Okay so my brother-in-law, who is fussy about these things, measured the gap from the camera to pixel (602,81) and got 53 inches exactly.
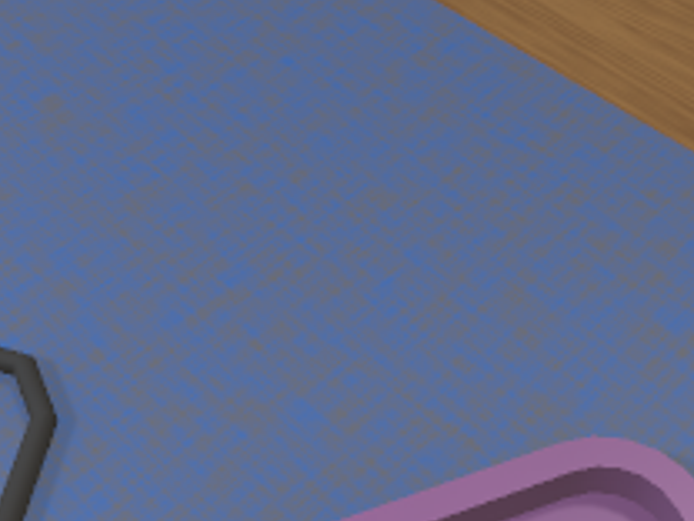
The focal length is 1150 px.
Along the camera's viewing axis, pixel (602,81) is 53 inches out.
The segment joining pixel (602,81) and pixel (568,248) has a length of 44.9 inches.
